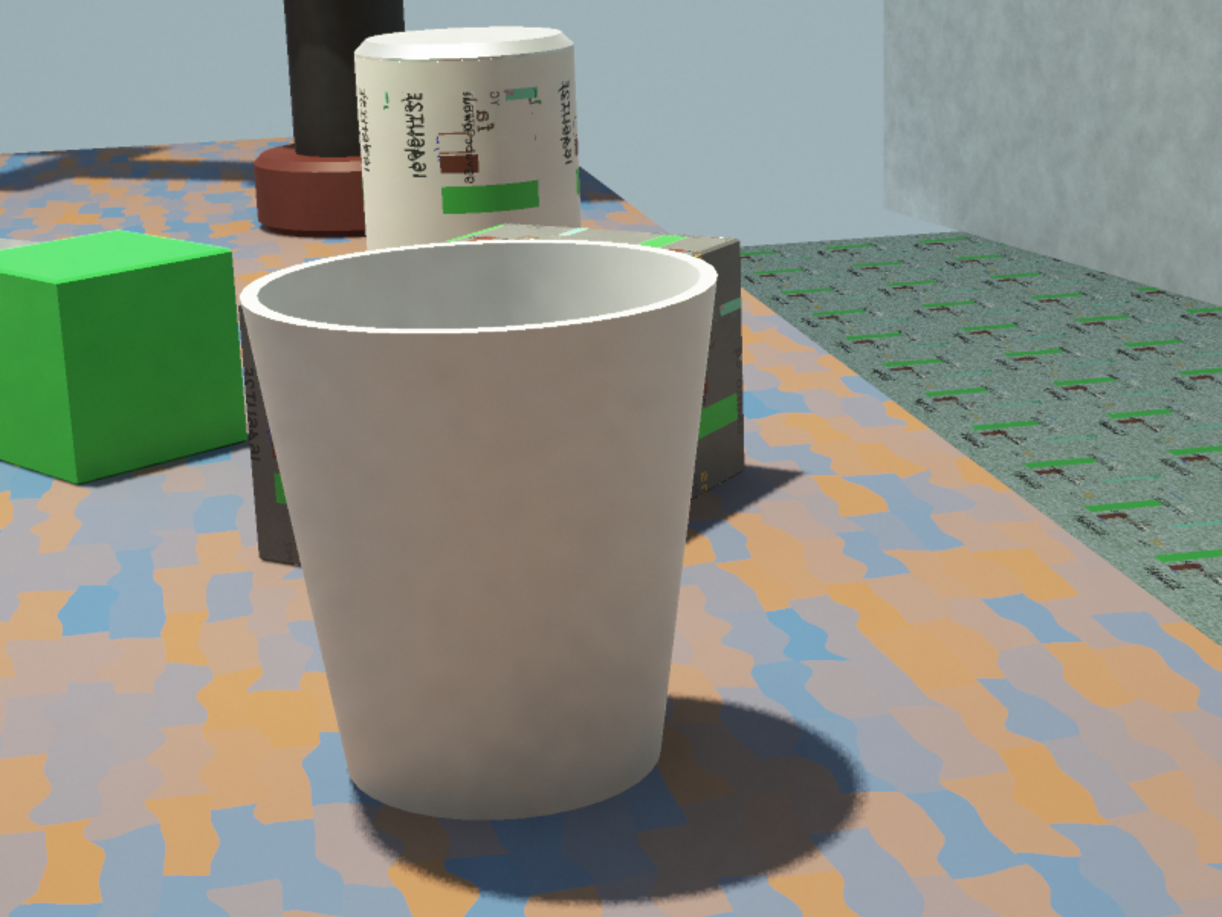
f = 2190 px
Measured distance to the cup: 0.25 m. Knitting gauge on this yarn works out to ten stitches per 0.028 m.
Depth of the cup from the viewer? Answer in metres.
0.25 m
